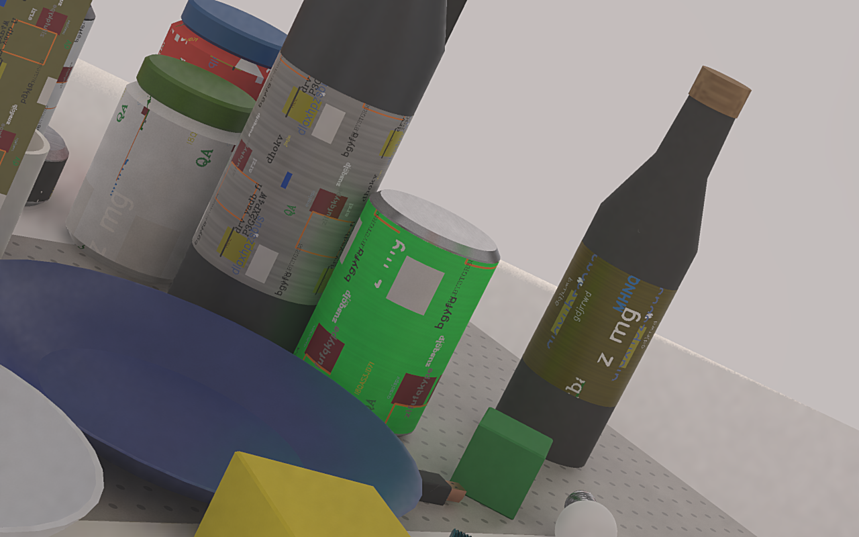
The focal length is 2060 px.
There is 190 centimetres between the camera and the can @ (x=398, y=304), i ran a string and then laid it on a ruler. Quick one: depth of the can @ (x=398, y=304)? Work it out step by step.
Depth ≈ 190.0 cm (as stated)
So the depth is 190.0 cm.
